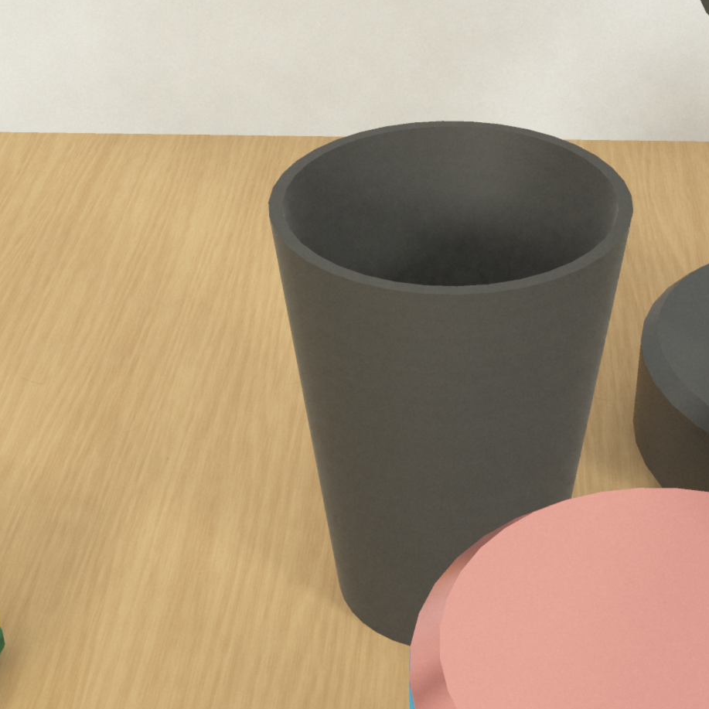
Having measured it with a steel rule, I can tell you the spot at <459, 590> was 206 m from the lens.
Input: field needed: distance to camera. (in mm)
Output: Roughly 206 mm. The 206 m figure must have the wrong number or unit.
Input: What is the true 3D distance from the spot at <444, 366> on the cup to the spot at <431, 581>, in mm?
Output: approximately 64 mm
